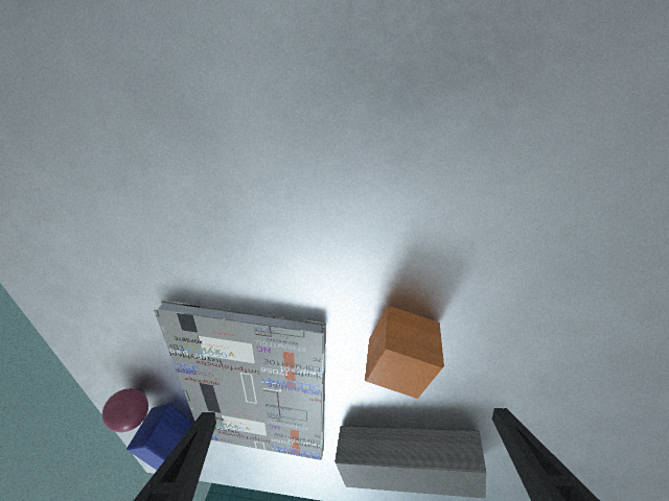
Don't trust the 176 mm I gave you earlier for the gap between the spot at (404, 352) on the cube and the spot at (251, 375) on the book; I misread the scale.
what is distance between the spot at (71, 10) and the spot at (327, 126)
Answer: Around 143 mm
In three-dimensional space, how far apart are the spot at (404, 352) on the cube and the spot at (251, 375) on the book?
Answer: Around 158 mm
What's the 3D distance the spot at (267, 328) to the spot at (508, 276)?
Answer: Around 179 mm
